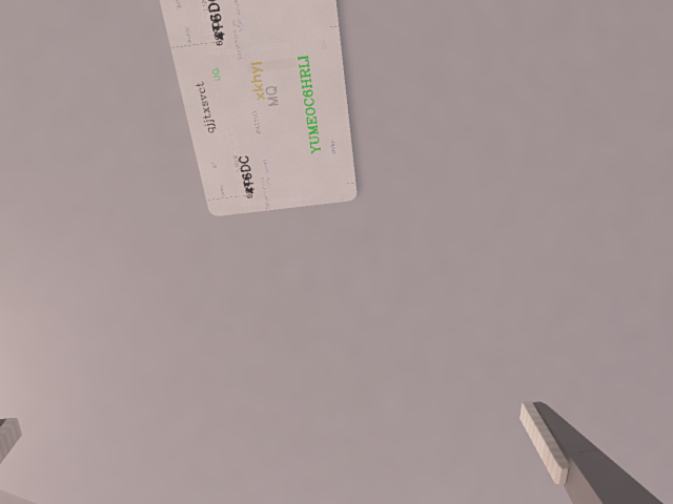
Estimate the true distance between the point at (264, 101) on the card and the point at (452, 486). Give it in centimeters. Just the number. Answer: 19.6
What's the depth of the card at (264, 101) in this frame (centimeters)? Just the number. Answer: 17.9
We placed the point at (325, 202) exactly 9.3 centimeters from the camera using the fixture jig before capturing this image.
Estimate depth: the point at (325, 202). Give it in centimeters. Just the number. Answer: 9.3
